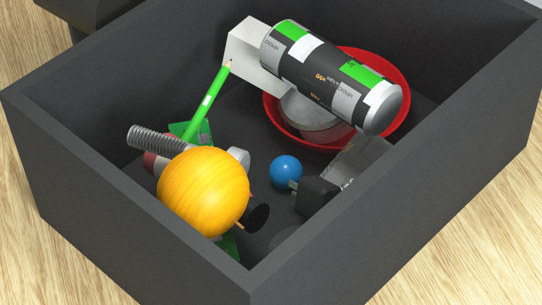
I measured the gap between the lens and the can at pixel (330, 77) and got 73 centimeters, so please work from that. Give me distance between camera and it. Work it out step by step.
Distance = 73.0 cm (from the question)
There's nothing to calculate: the depth is 73.0 cm.
